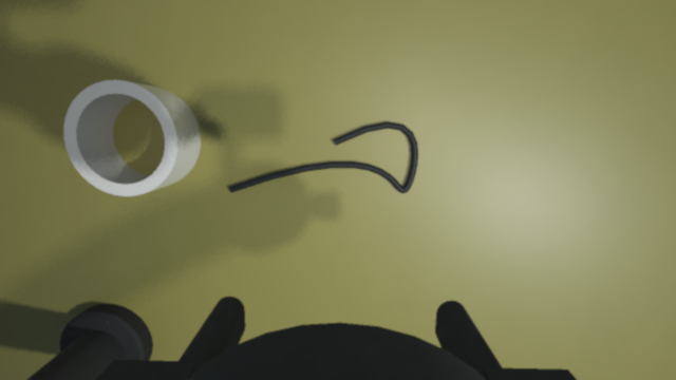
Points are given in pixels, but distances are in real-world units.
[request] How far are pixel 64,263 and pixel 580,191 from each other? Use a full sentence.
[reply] As the crow flies, pixel 64,263 to pixel 580,191 is 20.8 inches.
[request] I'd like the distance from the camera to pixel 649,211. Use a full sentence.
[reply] The camera sees pixel 649,211 at a depth of 13.7 inches.
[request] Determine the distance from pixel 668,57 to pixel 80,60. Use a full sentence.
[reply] The 3D distance between pixel 668,57 and pixel 80,60 comes to 21.2 inches.
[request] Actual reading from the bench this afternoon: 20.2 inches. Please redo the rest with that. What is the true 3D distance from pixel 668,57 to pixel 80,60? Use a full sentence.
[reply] A straight line from pixel 668,57 to pixel 80,60 would be 20.2 inches long.
